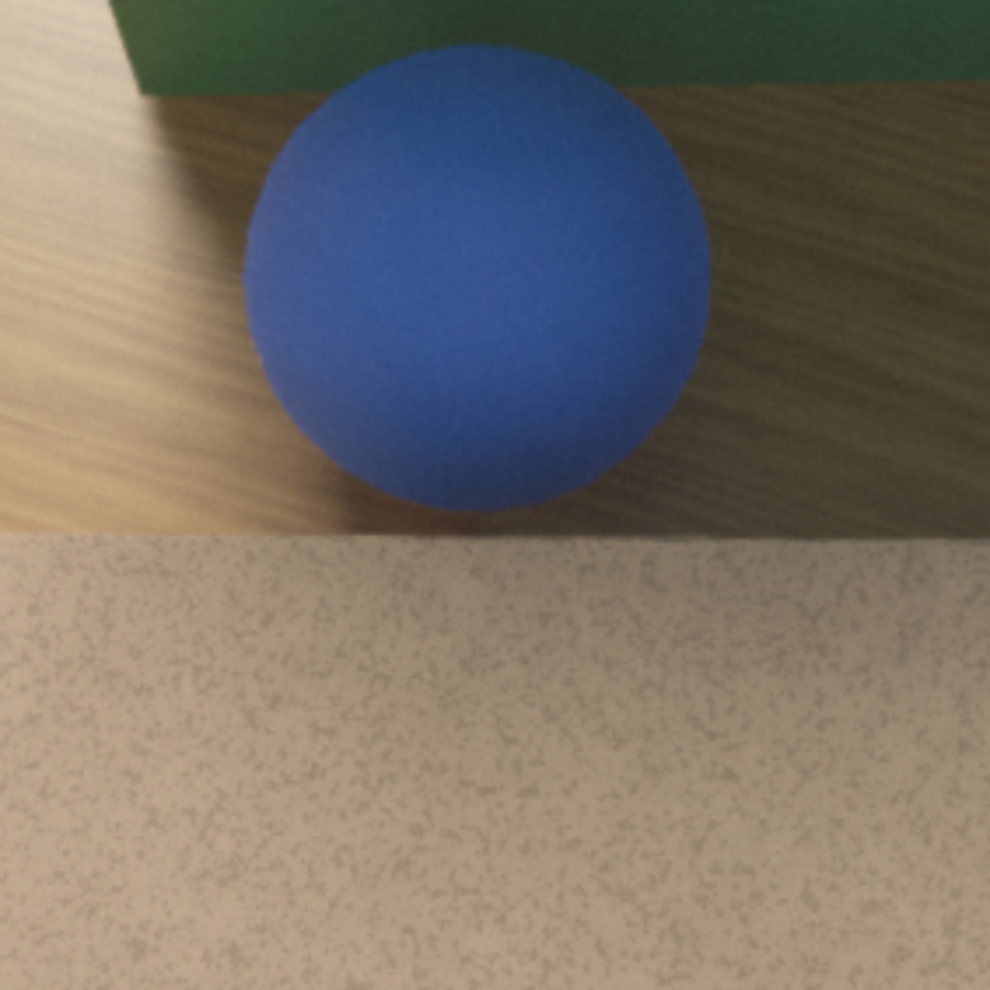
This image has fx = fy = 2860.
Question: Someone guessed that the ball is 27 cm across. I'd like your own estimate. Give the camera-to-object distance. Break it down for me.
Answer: Physical span ~ 6.4 cm
Edge pixels: (246, 278), (708, 278)
Span in pixels = 708 - 246 = 462 px
Depth = focal length * physical span / span in pixels = 2860 * 6.4 / 462 = 39.6 cm
